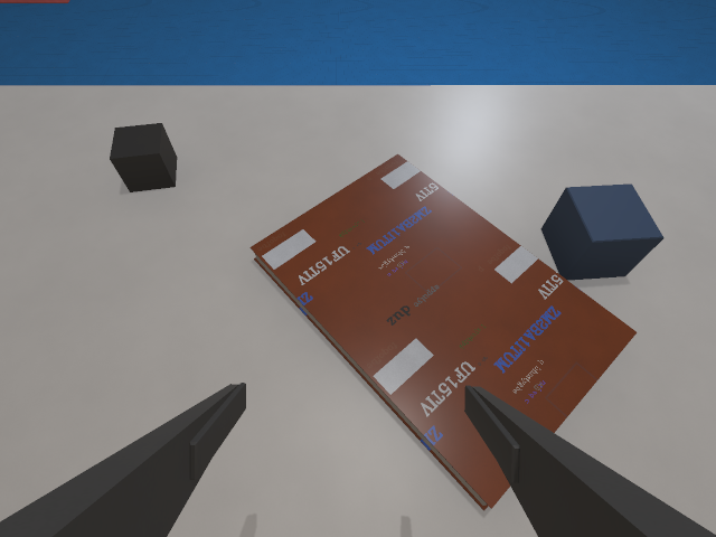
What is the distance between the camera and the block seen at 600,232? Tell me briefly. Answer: The camera is separated from the block seen at 600,232 by 29 cm.
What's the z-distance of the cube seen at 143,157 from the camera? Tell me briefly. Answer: The cube seen at 143,157 is at a depth of 34.2 cm.
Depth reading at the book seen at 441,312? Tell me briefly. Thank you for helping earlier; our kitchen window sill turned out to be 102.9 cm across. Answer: The book seen at 441,312 is at a depth of 29.3 cm.
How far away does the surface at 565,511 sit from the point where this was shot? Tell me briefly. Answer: Measured from the camera, the surface at 565,511 is 7.9 cm away.
